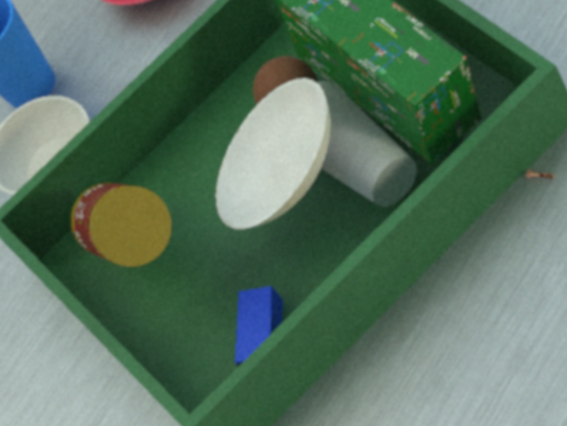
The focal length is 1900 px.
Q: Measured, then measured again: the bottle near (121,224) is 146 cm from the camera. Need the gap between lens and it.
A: 146 cm.
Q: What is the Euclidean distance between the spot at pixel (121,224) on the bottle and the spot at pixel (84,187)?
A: 20 cm.
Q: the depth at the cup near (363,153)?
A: 152 cm.
